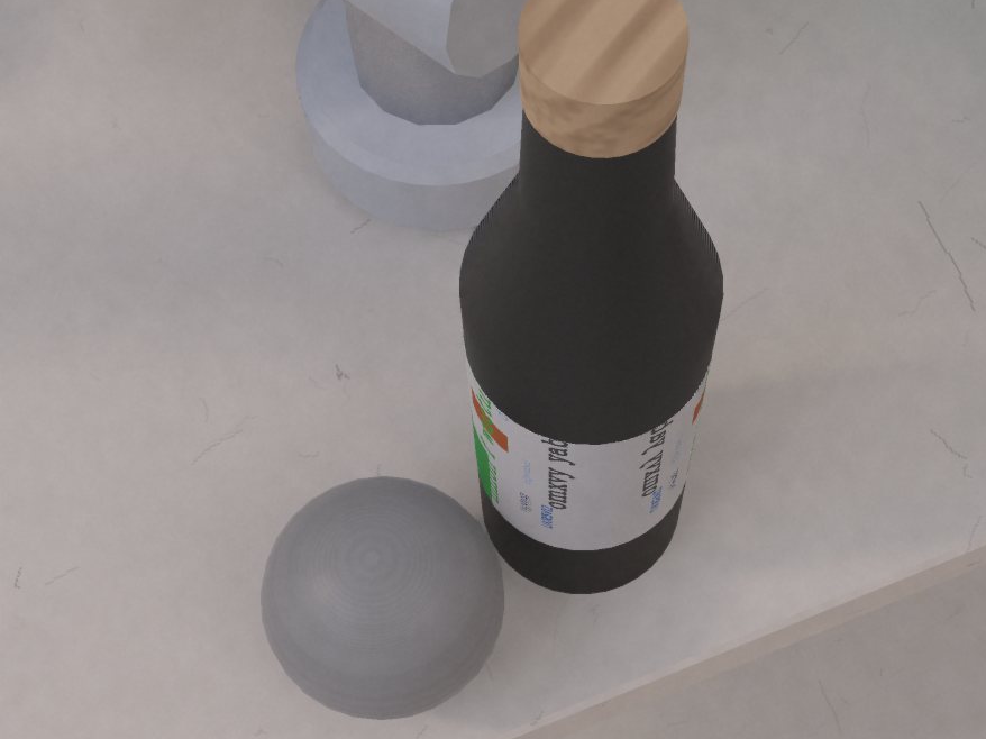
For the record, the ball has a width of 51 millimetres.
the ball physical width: 51 millimetres.
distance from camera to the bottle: 276 millimetres.
